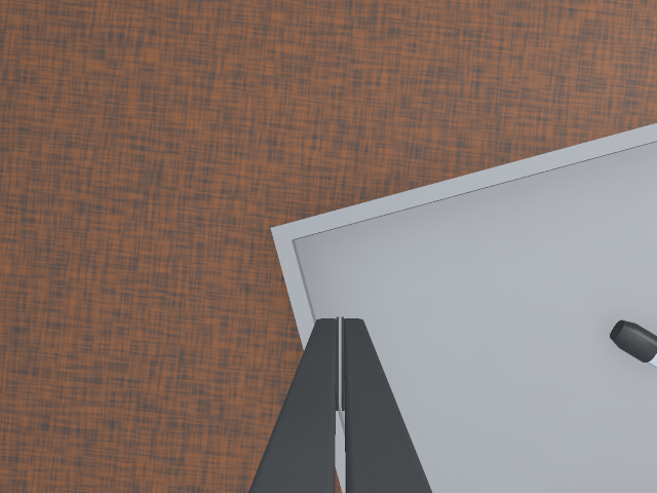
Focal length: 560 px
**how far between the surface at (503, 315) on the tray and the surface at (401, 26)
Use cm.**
15.3 cm

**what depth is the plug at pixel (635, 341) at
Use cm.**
26.5 cm

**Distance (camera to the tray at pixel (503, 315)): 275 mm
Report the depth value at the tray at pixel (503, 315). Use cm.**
27.5 cm

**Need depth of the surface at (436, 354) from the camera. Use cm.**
27.6 cm

